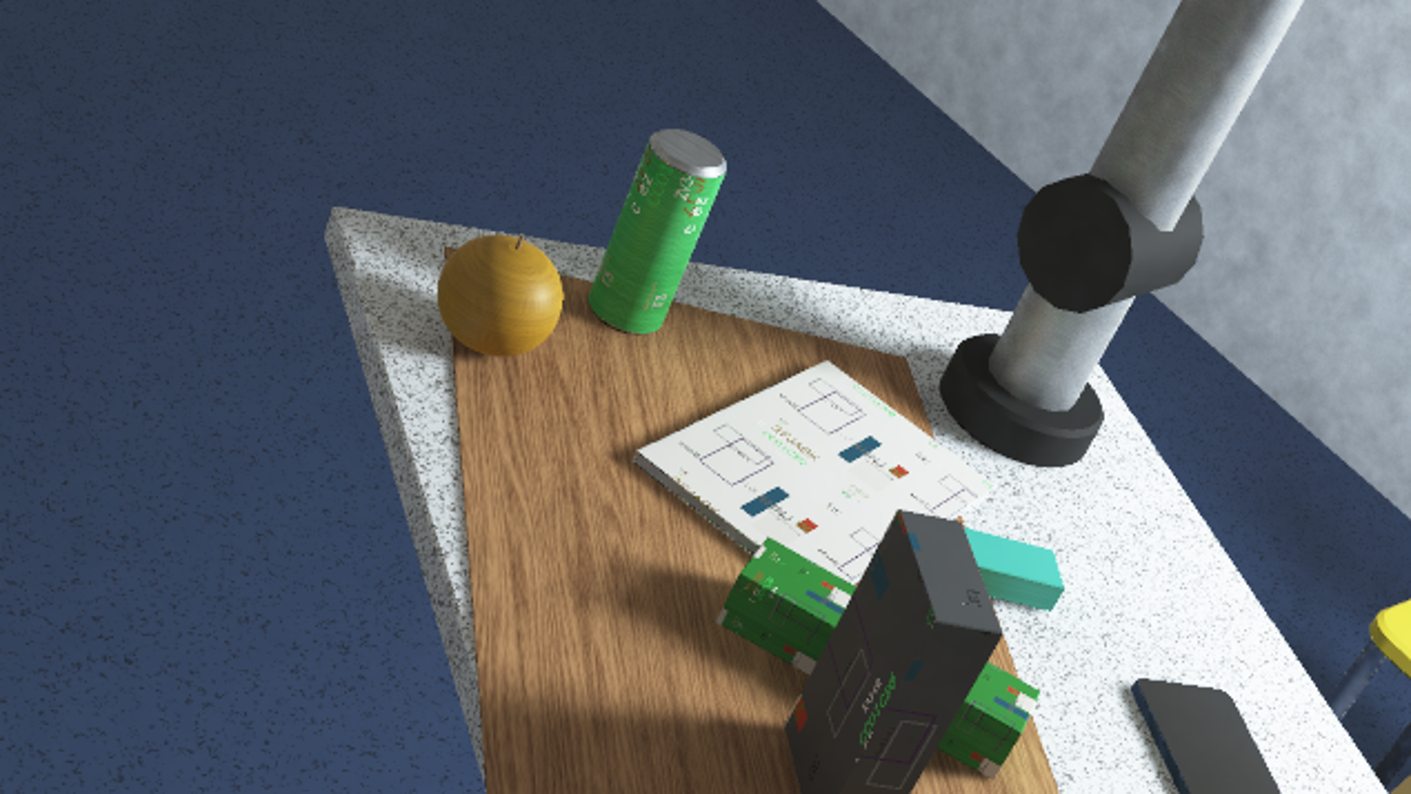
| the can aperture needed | 0.05m |
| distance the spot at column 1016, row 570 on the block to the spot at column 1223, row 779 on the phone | 0.18m |
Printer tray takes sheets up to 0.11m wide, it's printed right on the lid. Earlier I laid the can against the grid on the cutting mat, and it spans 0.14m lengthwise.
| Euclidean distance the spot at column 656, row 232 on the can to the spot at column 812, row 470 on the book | 0.18m |
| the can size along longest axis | 0.14m |
